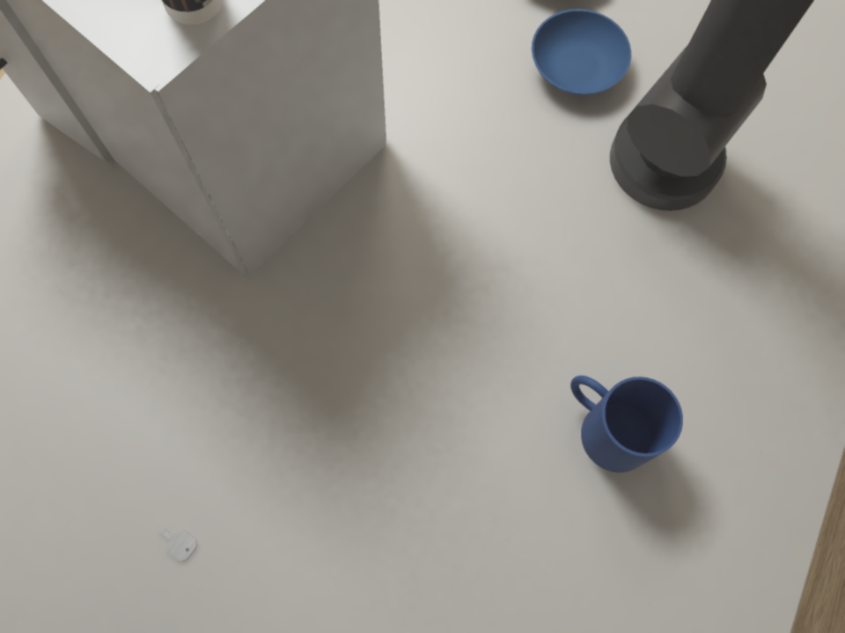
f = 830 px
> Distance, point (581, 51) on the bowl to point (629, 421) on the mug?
496mm
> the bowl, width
126mm
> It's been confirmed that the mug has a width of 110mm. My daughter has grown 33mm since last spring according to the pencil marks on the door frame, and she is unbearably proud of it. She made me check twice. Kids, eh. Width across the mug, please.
110mm
